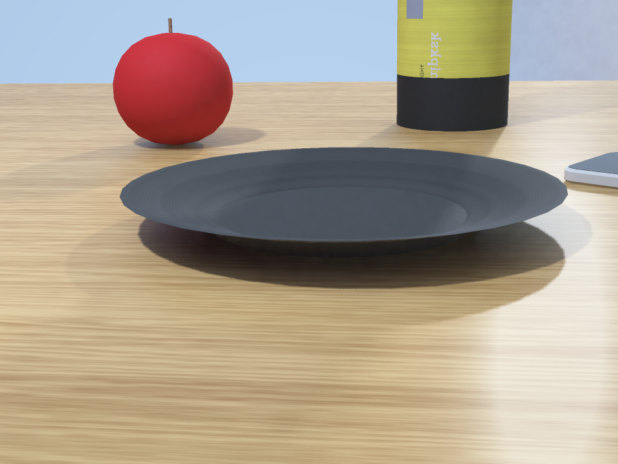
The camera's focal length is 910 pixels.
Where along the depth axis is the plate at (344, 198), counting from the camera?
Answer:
18 inches
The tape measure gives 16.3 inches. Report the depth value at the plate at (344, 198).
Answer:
16.3 inches
